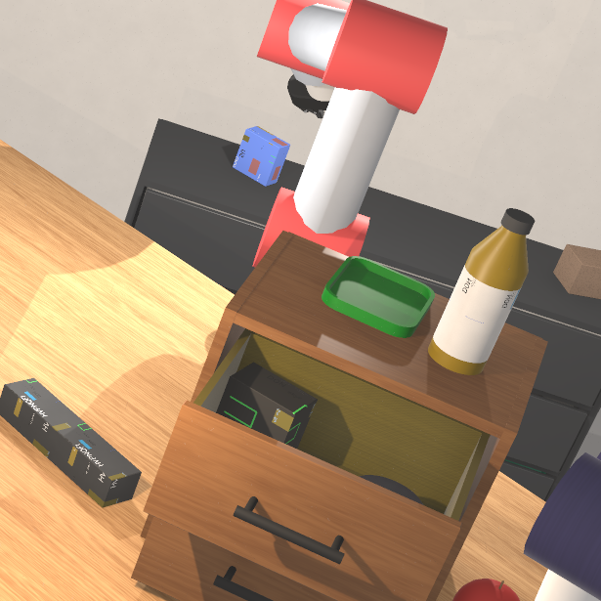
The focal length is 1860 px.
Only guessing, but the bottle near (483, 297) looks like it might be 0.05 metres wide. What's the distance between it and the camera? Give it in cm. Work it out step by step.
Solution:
Actual size ≈ 5.8 cm
Edges: (459, 278), (513, 302)
Apparent size = √((513 - 459)² + (302 - 278)²) = 59 px
Distance = focal length · actual size / apparent size = 1860 · 5.8 / 59 = 182.8 cm
